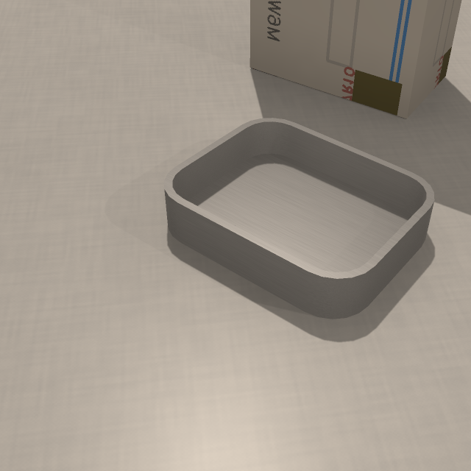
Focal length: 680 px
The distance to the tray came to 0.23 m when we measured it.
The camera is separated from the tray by 0.23 m.
